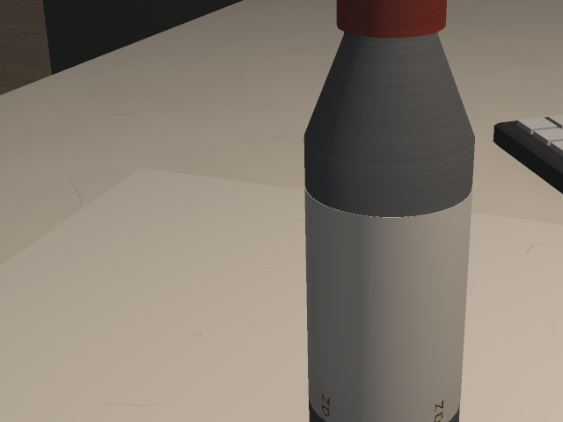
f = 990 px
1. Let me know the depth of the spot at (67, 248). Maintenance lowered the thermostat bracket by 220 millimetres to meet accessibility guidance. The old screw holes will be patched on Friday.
Close to 461 millimetres.
